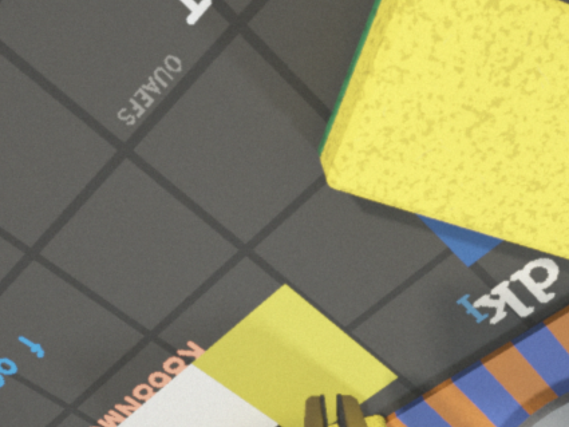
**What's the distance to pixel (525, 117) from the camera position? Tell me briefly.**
Estimated at 4.8 inches.

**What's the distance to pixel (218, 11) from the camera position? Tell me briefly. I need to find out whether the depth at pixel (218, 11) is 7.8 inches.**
Pixel (218, 11) sits about 5.2 inches away.

